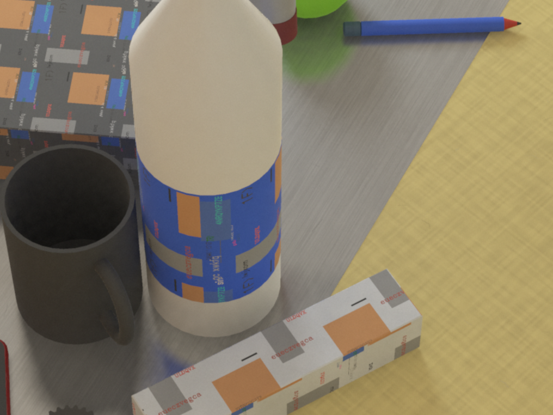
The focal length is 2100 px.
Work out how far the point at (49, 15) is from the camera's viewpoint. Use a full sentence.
The point at (49, 15) is at a depth of 145 centimetres.
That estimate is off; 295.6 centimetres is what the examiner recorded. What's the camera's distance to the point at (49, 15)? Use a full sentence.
The range from the camera to the point at (49, 15) is 295.6 centimetres.
